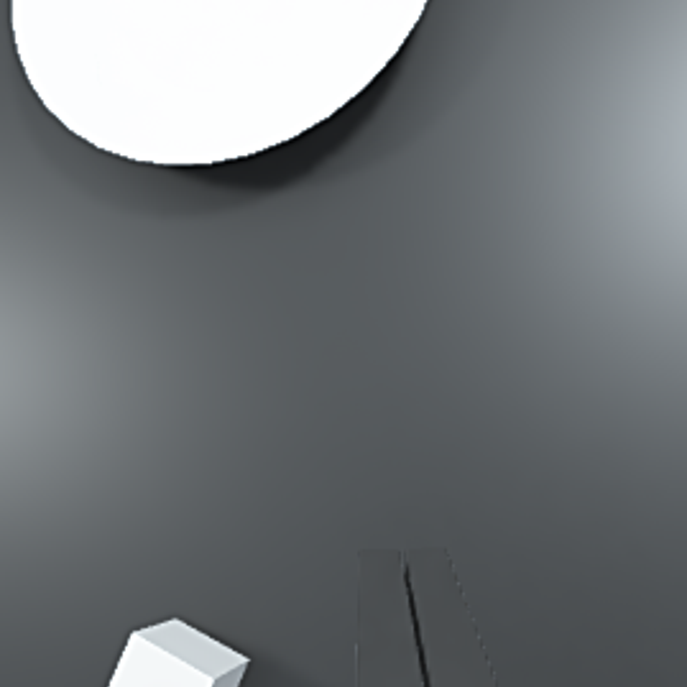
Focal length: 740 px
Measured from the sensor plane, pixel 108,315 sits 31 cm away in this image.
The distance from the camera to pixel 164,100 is 31.7 cm.
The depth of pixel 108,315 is 31 cm.
